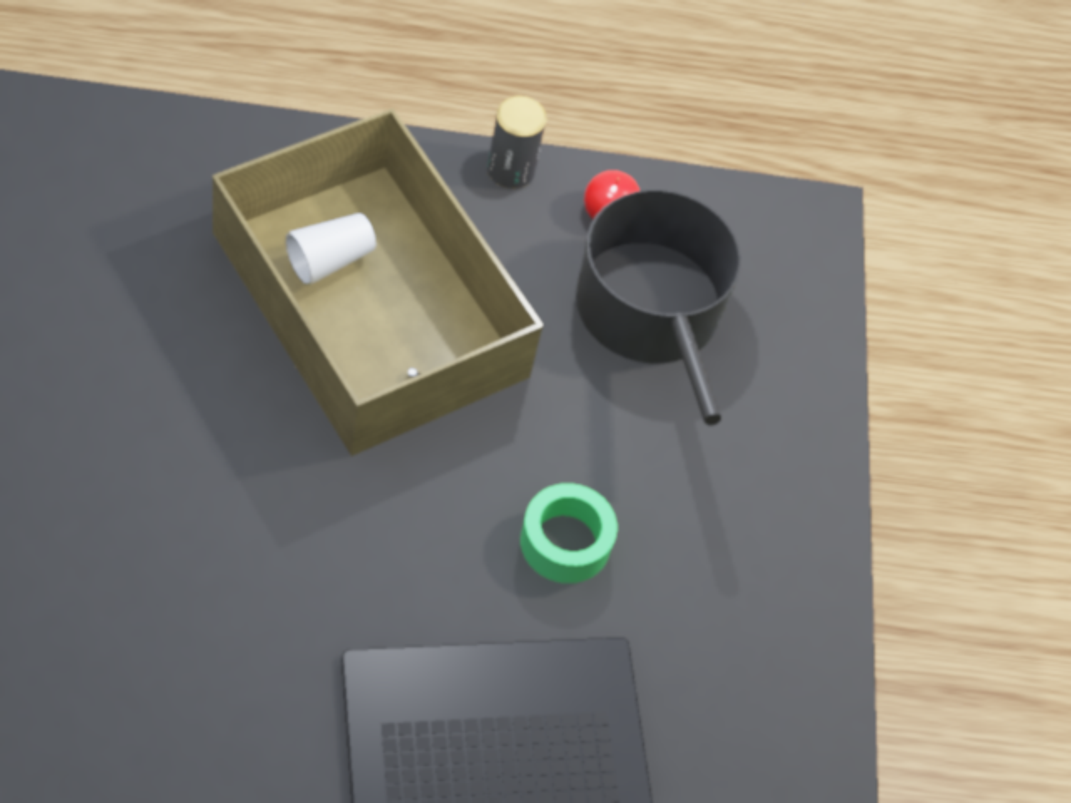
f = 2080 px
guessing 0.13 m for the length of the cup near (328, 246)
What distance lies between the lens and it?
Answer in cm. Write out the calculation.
Real span ≈ 11.3 cm
Edges: (292, 261), (371, 234)
Apparent span = sqrt((371 - 292)^2 + (261 - 234)^2) = 83 px
Depth = focal length * real span / apparent span = 2080 * 11.3 / 83 = 283.2 cm
